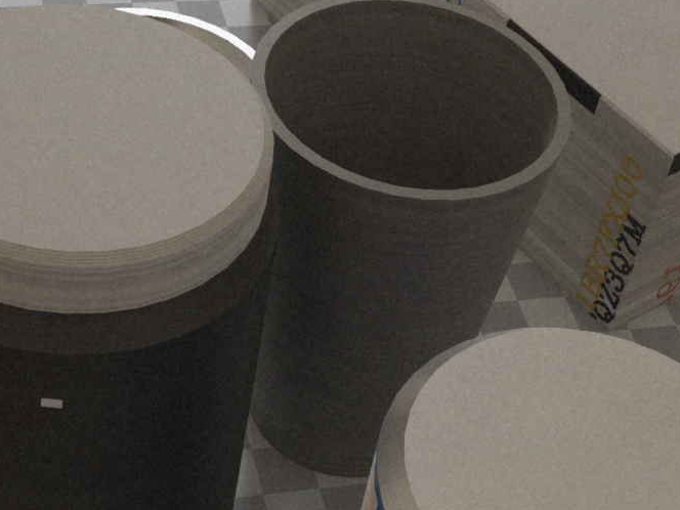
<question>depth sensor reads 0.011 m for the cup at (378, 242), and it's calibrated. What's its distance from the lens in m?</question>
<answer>It looks closer to 0.357 m, so I'd double-check that 0.011 m.</answer>
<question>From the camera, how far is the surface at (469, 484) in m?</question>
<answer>Approximately 0.287 m</answer>
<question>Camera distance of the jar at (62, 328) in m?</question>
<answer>Approximately 0.296 m</answer>
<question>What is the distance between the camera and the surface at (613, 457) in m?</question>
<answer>Approximately 0.296 m</answer>
